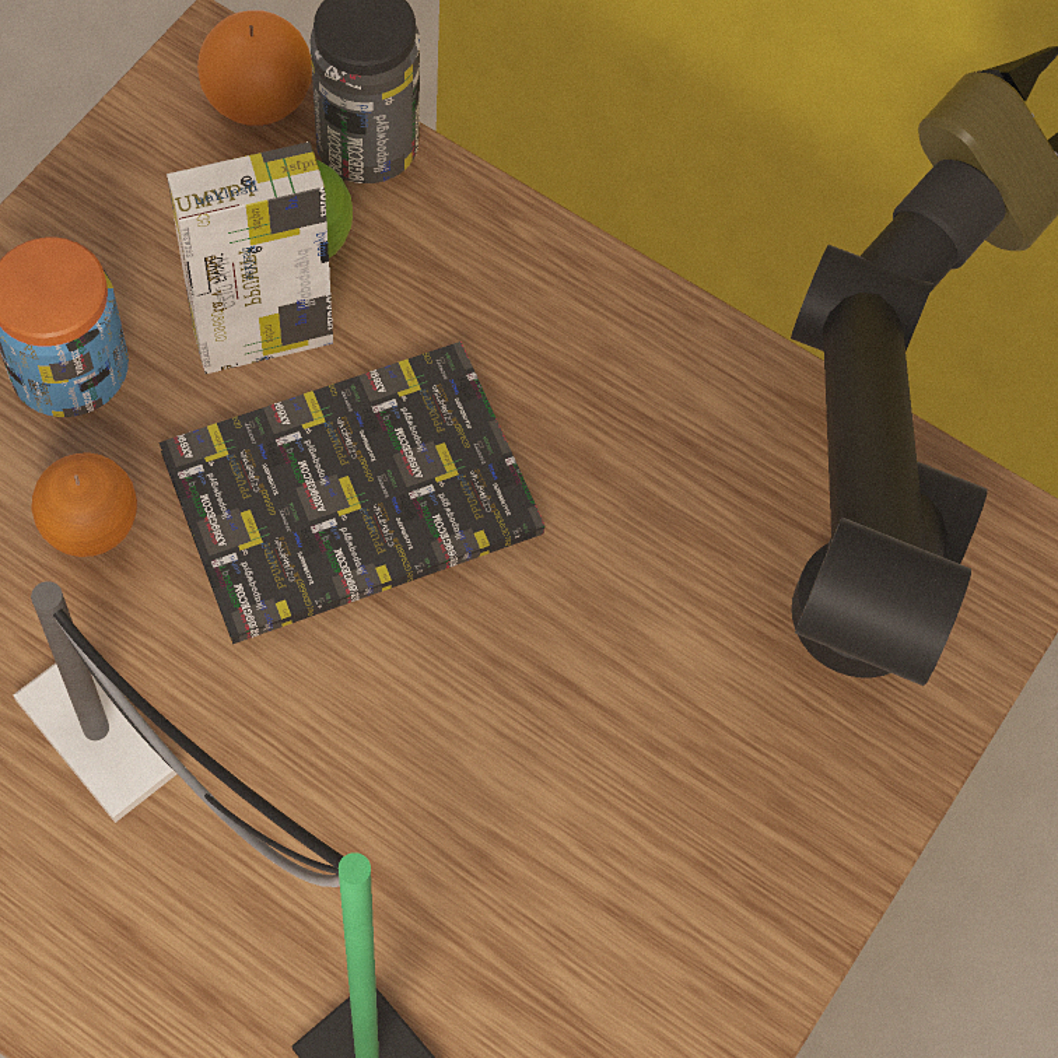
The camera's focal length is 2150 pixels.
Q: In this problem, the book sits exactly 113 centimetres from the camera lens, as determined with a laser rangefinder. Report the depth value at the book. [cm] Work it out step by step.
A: Depth = 113.0 cm (your figure)
No estimate is needed, so the answer is 113.0 cm.
